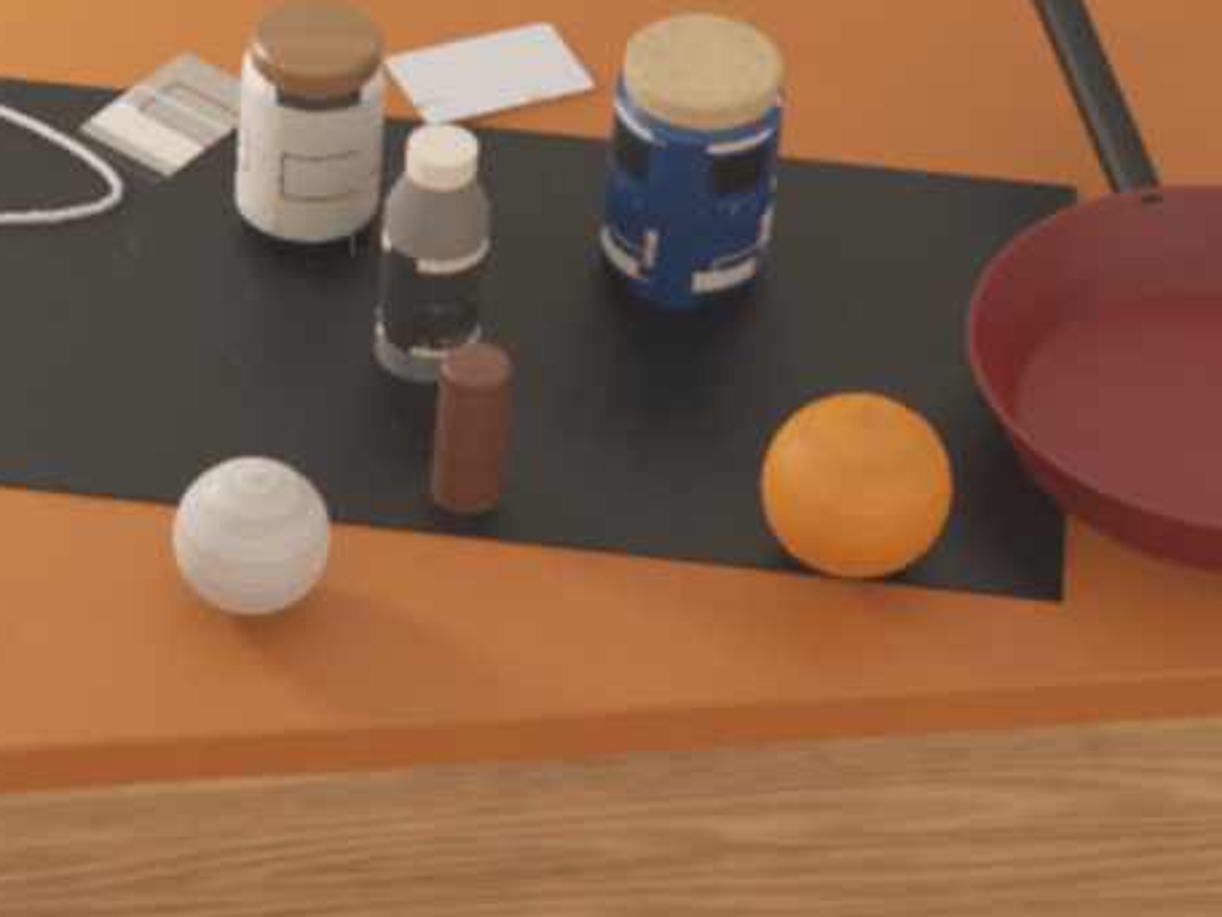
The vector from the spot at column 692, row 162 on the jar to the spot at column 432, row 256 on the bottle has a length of 0.4 feet.
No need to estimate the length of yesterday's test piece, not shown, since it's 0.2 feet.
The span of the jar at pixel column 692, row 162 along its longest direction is 0.4 feet.
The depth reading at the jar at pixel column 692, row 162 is 9.3 feet.
